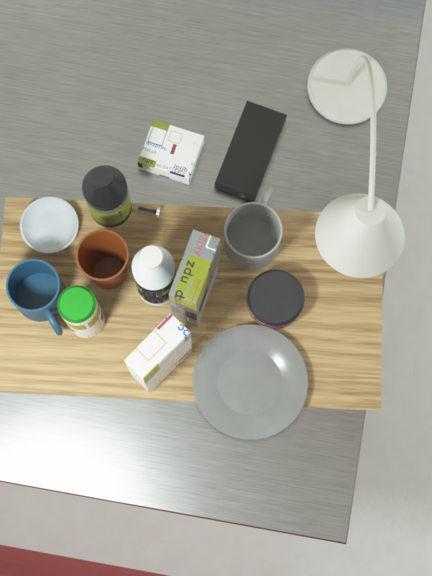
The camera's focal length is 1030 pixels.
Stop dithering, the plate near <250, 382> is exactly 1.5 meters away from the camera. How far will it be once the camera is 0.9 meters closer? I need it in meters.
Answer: 0.6 meters
